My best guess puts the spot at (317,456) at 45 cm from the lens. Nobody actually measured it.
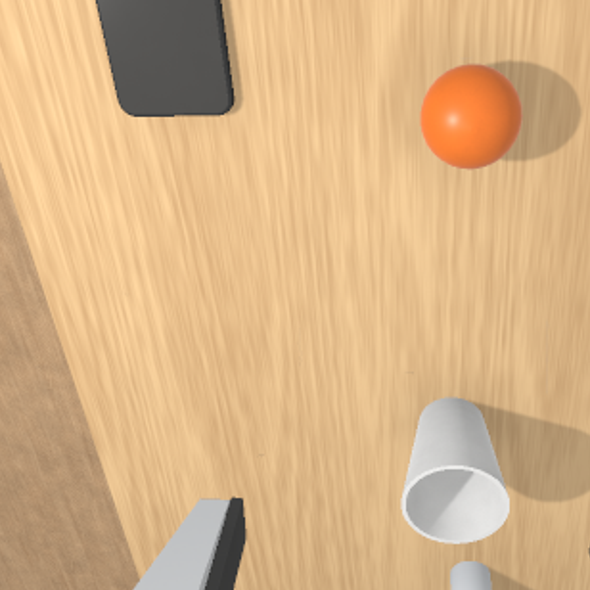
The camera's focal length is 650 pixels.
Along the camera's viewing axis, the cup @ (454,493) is 46.1 cm out.
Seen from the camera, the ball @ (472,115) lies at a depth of 32.4 cm.
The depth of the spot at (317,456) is 52.7 cm.
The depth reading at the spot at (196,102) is 39.8 cm.
